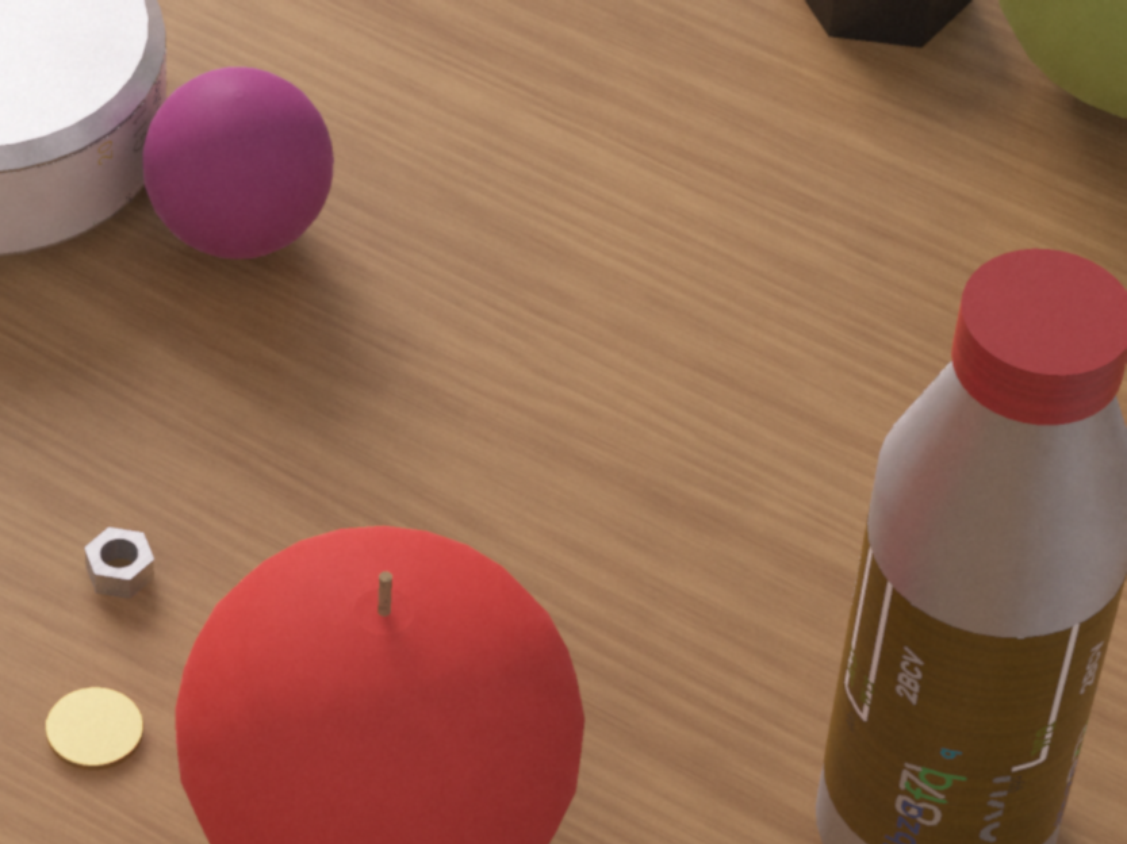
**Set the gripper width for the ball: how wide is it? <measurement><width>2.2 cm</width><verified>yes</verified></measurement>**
2.2 cm.

